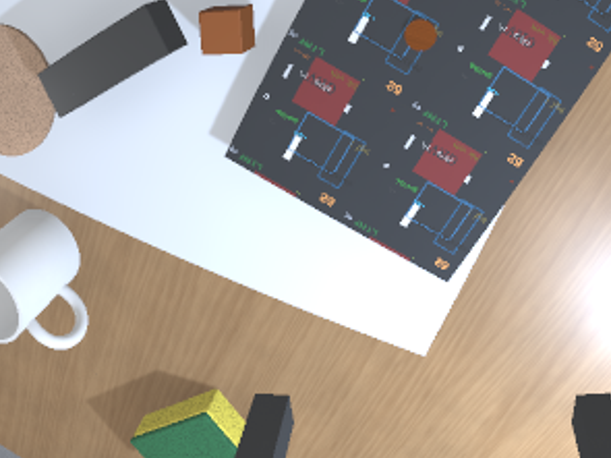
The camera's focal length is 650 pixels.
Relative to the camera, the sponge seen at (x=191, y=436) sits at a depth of 51 centimetres.
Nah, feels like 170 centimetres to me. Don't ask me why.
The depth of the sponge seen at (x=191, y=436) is 51 centimetres.
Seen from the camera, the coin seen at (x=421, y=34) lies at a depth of 36 centimetres.
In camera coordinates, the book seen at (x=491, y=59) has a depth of 36 centimetres.
